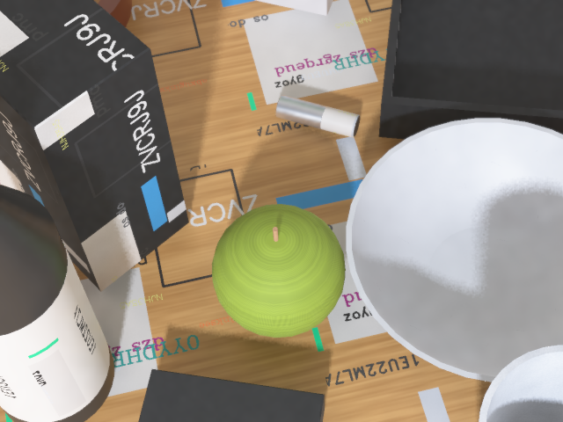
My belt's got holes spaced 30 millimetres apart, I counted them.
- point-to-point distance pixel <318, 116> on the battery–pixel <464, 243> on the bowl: 118 millimetres
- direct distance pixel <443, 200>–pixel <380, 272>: 64 millimetres
